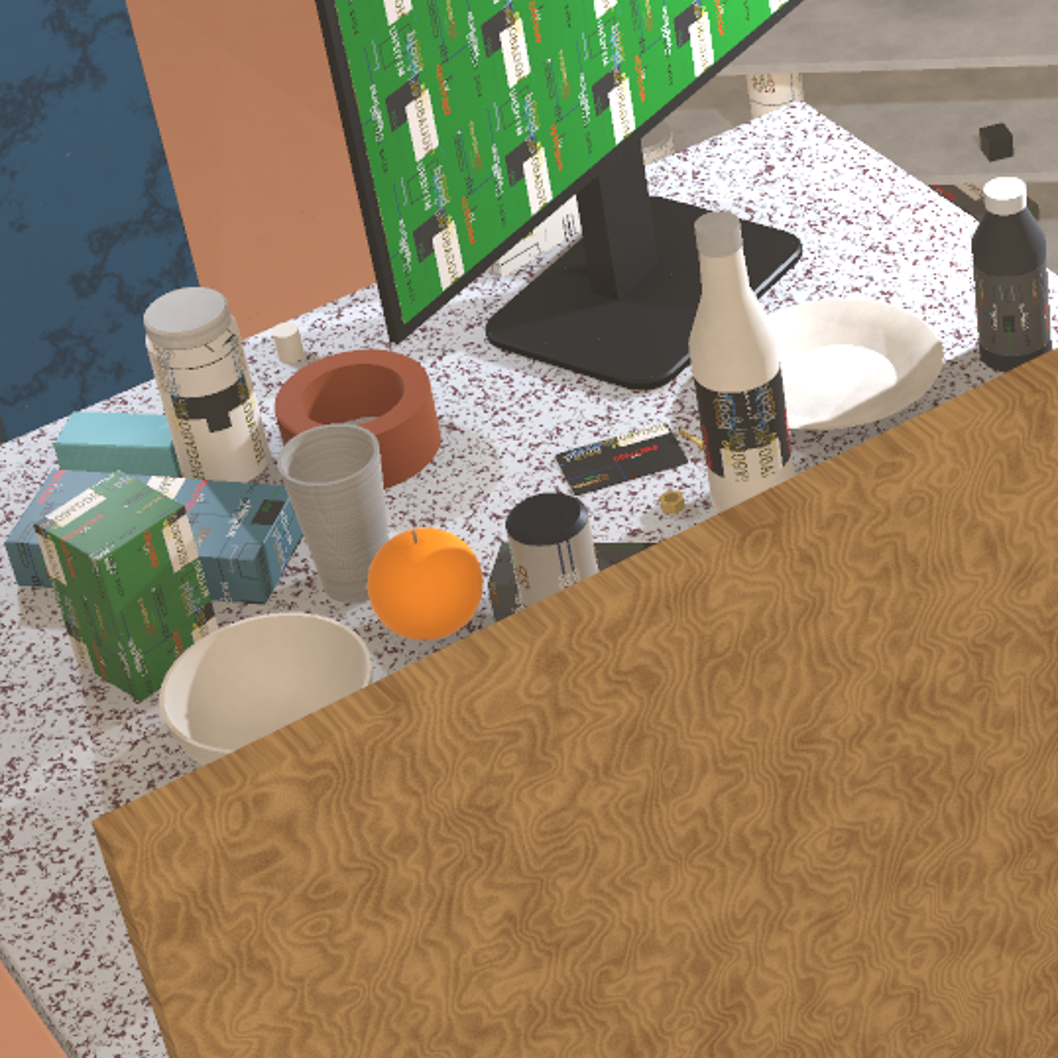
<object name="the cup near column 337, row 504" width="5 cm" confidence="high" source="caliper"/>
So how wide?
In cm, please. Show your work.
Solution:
True size ≈ 5.0 cm (your figure)
There's nothing to calculate: the width is 5.0 cm.
